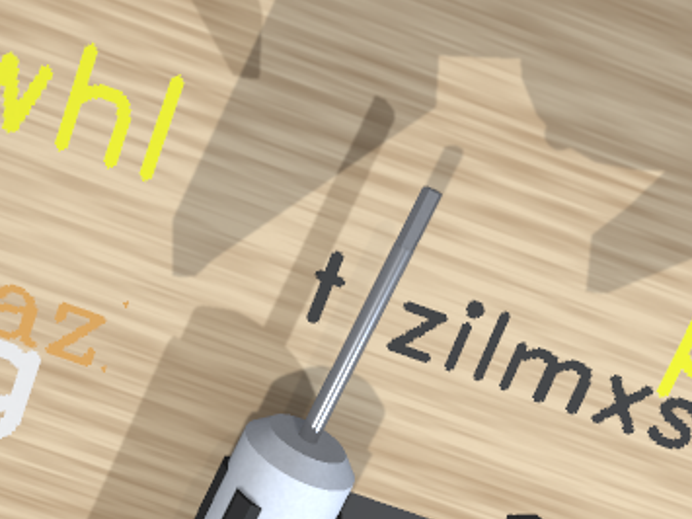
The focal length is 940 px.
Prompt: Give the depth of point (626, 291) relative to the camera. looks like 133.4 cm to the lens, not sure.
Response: ~16.4 cm

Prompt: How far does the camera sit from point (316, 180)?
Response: ~15.5 cm

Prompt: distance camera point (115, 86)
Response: ~14.9 cm

